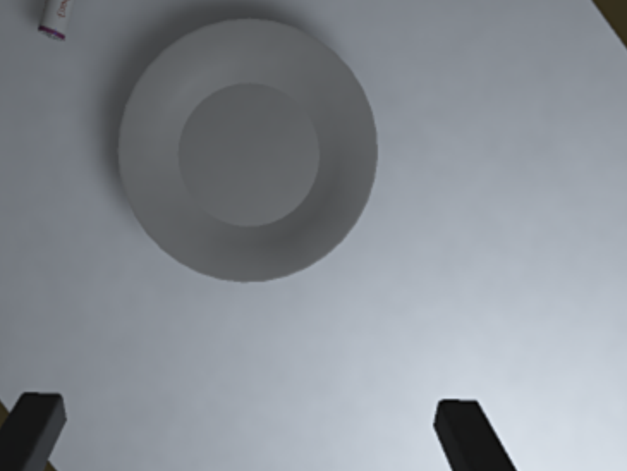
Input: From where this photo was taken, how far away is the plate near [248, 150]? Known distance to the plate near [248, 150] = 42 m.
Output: 42 m can't be right. It looks like about 42cm.
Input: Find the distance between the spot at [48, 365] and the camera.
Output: Around 43cm.
